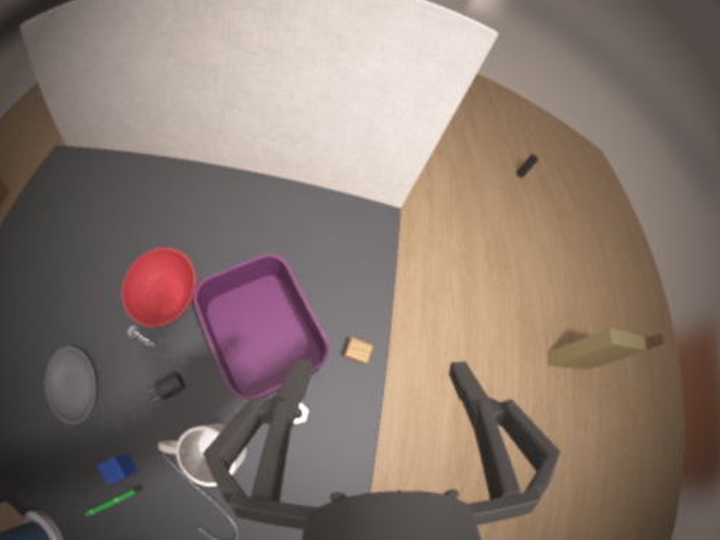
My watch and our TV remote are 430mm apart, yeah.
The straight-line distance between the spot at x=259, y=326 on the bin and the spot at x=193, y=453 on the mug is 202mm.
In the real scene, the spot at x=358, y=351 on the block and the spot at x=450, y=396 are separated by 1049mm, point to point.
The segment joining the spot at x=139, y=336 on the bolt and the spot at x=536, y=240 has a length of 2292mm.
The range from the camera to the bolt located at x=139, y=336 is 329mm.
